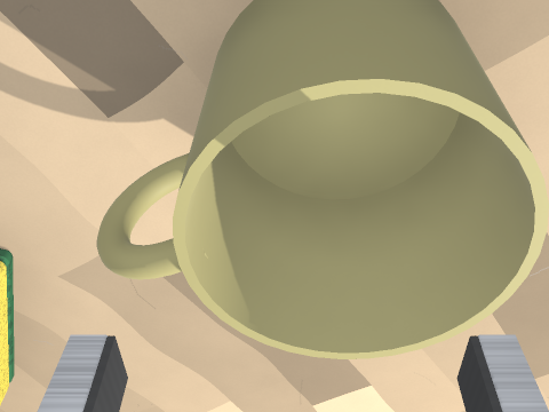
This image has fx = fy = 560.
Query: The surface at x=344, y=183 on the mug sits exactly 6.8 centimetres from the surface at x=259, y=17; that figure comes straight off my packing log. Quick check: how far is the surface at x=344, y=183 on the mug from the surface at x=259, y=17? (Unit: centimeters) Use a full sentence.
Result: In the real scene, the surface at x=344, y=183 on the mug and the surface at x=259, y=17 are separated by 6.8 centimetres, point to point.
